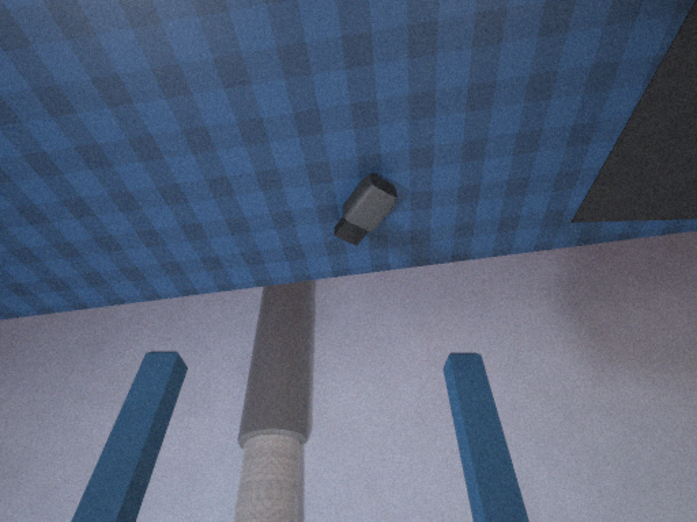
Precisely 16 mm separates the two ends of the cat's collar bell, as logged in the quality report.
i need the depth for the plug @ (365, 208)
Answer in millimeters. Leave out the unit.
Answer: 205
